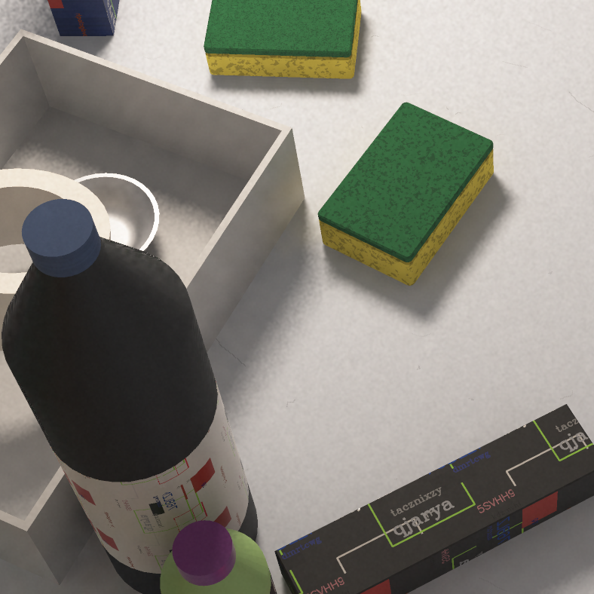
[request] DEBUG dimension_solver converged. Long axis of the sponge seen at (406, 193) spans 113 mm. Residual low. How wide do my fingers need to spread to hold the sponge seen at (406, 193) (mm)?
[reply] 76 mm
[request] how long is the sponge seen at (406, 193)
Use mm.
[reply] 113 mm
